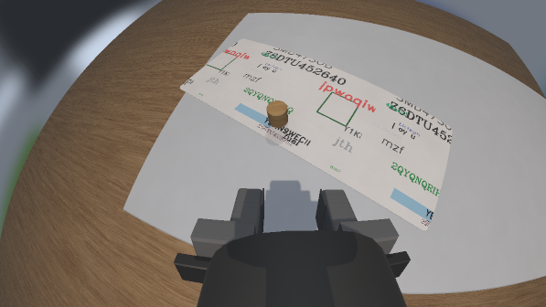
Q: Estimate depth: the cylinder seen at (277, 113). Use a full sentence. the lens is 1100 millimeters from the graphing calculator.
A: The camera sees the cylinder seen at (277, 113) at a depth of 322 millimeters.
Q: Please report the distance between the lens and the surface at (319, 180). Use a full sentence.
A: Along the camera's viewing axis, the surface at (319, 180) is 297 millimeters out.
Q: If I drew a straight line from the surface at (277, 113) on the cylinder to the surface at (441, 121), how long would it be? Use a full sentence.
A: The straight-line distance between the surface at (277, 113) on the cylinder and the surface at (441, 121) is 325 millimeters.
